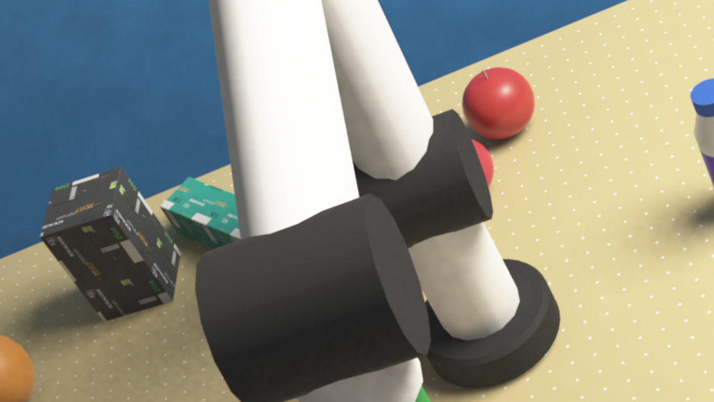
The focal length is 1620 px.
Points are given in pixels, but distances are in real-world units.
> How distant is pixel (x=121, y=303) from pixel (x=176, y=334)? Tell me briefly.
Around 7.4 centimetres, point to point.
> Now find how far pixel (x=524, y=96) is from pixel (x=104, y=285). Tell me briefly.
~42.7 centimetres
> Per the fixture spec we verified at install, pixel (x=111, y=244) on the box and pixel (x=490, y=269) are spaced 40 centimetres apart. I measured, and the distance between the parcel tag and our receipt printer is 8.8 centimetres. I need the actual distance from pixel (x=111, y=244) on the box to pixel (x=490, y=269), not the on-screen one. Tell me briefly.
40 centimetres
